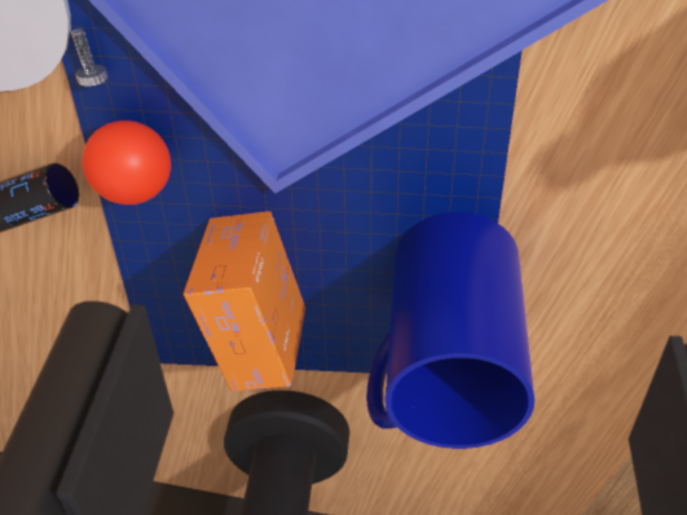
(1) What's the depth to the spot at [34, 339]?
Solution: about 56.2 centimetres
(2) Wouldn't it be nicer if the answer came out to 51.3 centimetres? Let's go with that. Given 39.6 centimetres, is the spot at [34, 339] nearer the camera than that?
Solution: nope
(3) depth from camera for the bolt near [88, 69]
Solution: about 40.8 centimetres
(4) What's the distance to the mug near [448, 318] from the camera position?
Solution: about 39.2 centimetres
